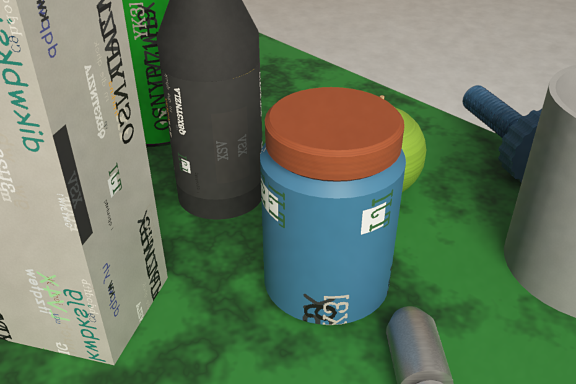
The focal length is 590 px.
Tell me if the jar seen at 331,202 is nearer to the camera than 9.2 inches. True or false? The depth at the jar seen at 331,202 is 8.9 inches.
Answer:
true
